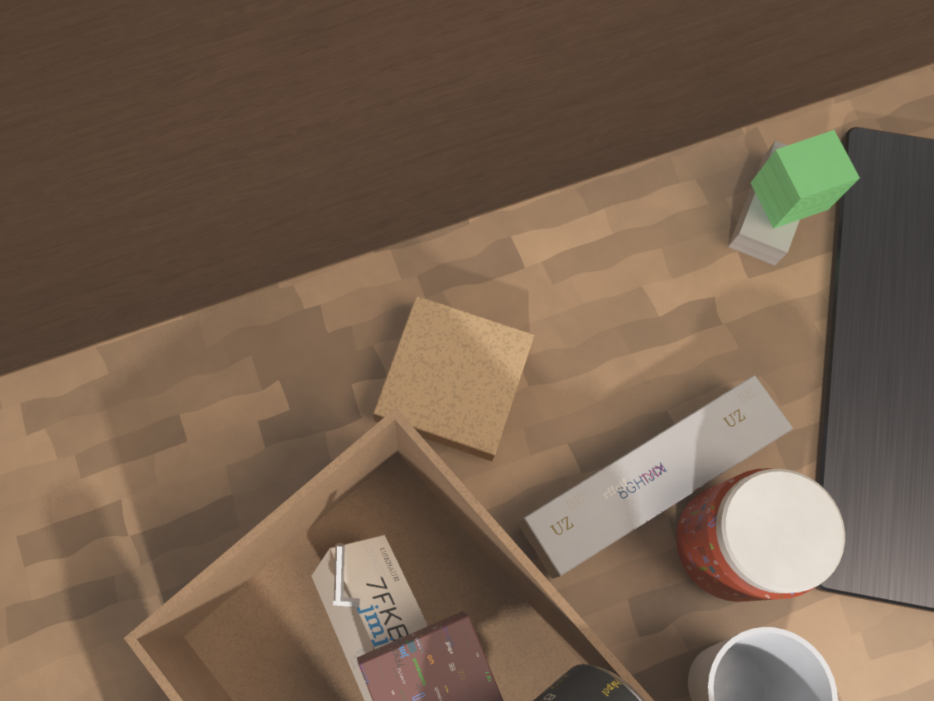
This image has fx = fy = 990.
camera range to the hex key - 23.6 inches
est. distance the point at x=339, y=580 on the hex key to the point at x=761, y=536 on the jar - 9.9 inches
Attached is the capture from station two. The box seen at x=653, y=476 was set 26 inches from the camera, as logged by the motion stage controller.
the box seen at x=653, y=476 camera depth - 26 inches
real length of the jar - 4.4 inches
